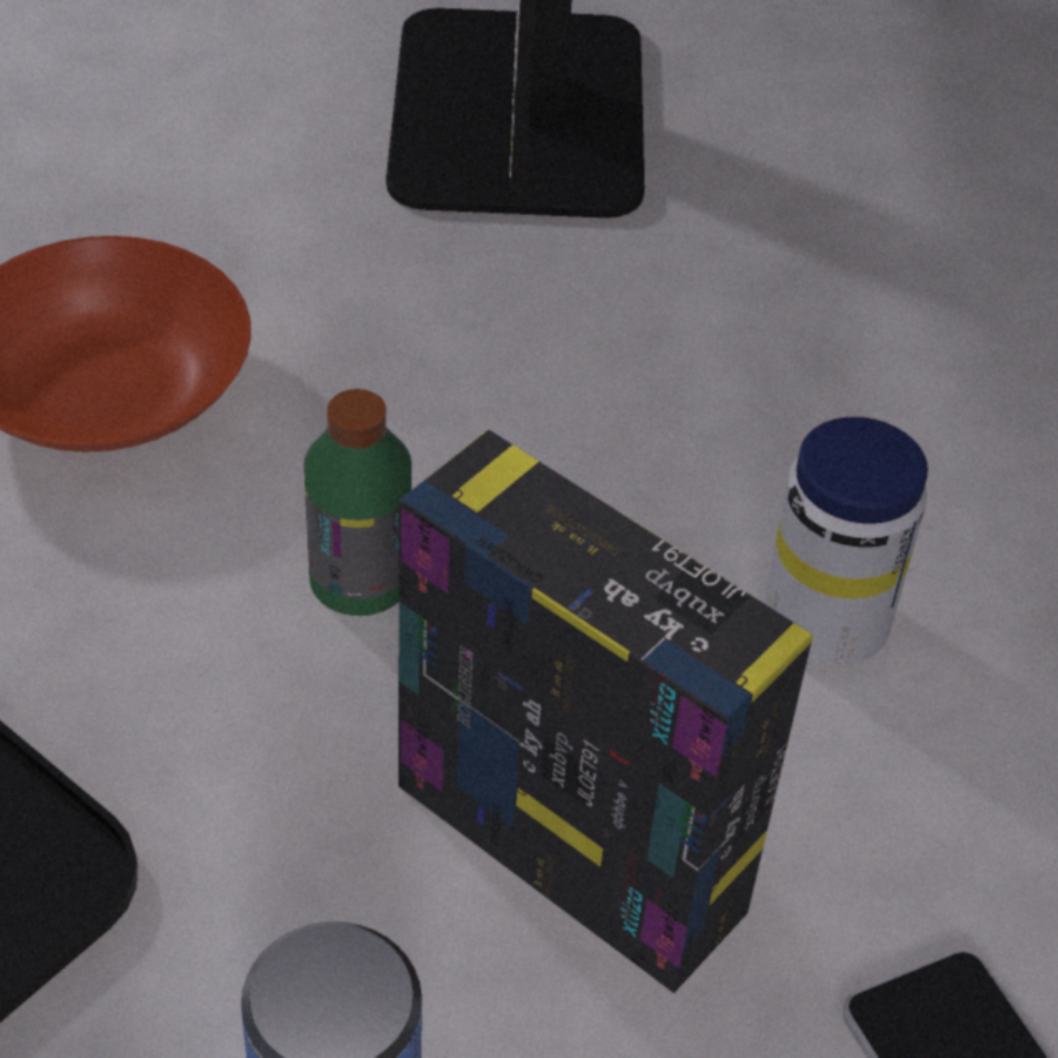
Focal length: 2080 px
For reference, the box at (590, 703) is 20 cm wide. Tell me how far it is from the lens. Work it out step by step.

Physical span = 20.0 cm (your figure)
Opposite edges: (399, 595), (767, 829)
Span in pixels = sqrt((767 - 399)^2 + (829 - 595)^2) = 436 px
Distance = focal length * physical span / span in pixels = 2080 * 20.0 / 436 = 95.4 cm
